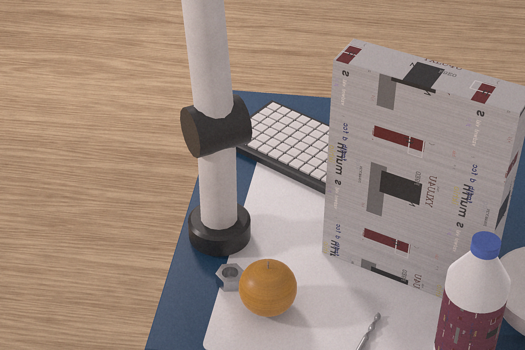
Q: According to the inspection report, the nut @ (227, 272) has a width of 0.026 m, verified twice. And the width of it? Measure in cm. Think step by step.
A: Actual span ≈ 2.6 cm (your figure)
So the width is 2.6 cm.
